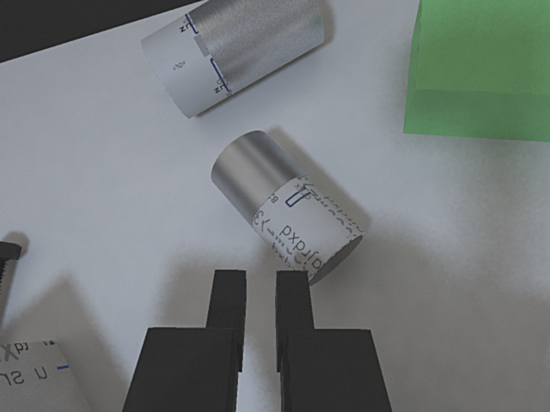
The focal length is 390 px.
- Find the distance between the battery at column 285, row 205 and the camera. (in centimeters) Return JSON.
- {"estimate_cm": 11.9}
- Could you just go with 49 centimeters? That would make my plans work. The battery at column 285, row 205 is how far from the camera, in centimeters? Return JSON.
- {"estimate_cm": 11.9}
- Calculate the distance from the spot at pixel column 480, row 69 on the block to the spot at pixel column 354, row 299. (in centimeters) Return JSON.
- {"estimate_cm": 8.1}
